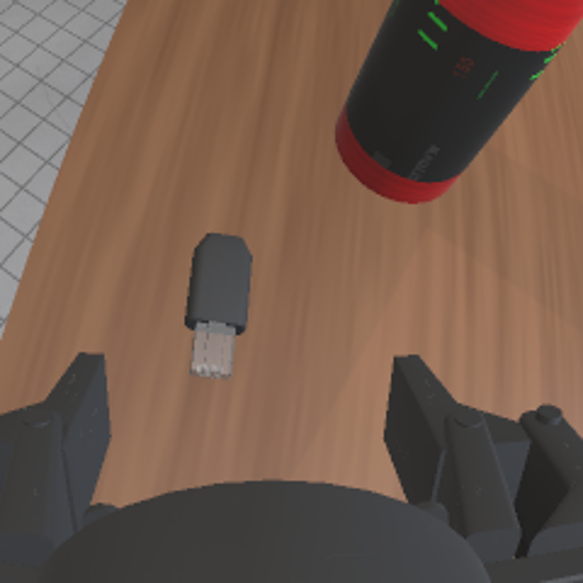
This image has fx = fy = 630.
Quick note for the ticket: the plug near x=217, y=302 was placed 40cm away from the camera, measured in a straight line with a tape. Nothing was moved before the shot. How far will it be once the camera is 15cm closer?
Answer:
25cm
